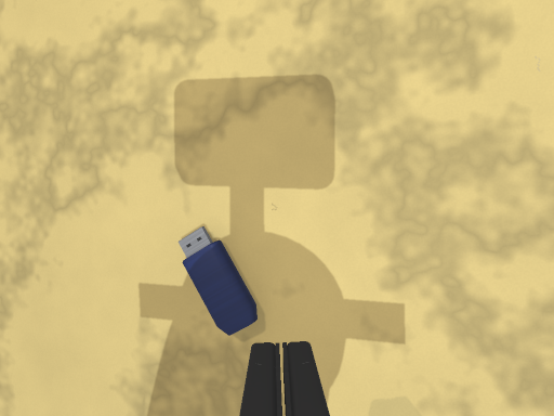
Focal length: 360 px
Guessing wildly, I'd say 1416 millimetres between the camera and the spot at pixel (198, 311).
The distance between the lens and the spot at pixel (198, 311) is 172 millimetres.
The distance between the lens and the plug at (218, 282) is 158 millimetres.
